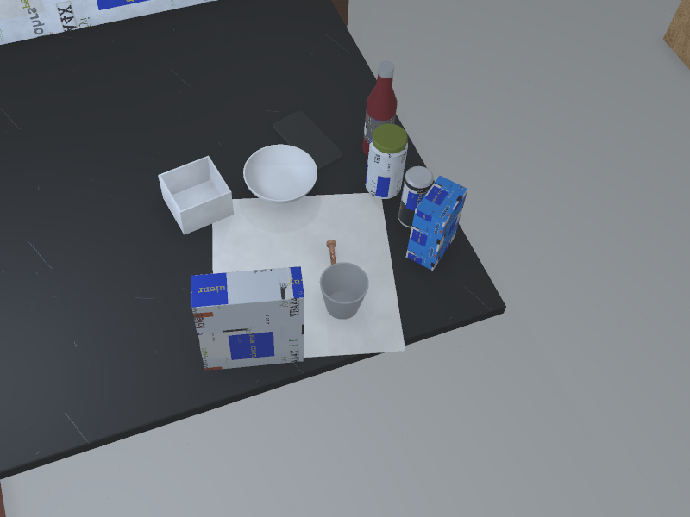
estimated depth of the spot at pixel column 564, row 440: 2.17 m.
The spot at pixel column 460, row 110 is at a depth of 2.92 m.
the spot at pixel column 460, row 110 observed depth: 2.92 m.
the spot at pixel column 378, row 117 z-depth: 1.66 m.
